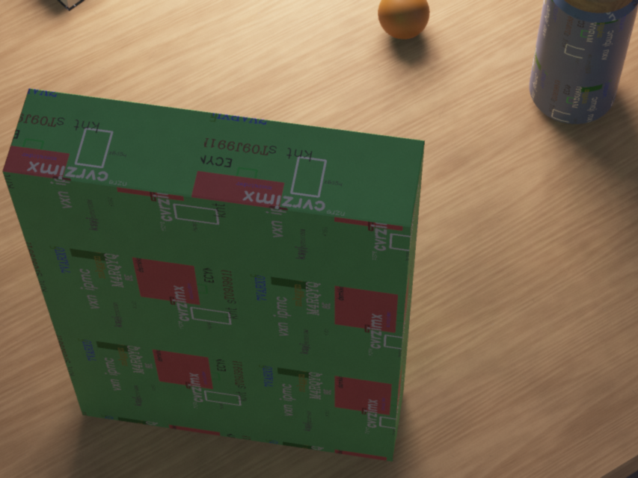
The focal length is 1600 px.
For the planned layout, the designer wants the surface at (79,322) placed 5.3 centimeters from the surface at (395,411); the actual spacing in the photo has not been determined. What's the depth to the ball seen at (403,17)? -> approx. 120.6 centimeters
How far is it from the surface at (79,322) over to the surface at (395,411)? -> approx. 20.1 centimeters
